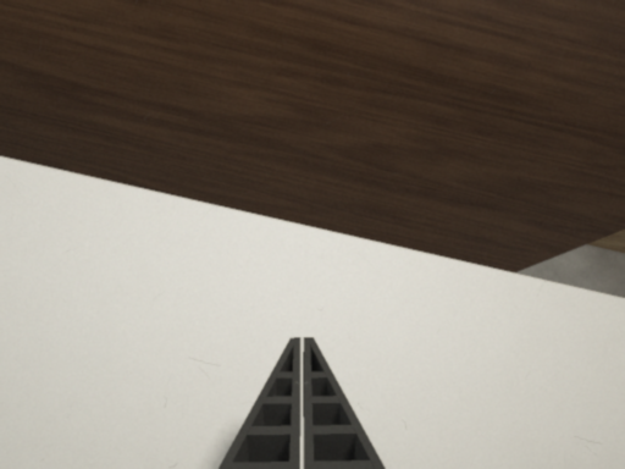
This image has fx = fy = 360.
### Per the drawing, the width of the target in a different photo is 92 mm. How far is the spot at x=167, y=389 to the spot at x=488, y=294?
241 mm

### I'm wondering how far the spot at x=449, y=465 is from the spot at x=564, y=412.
96 mm

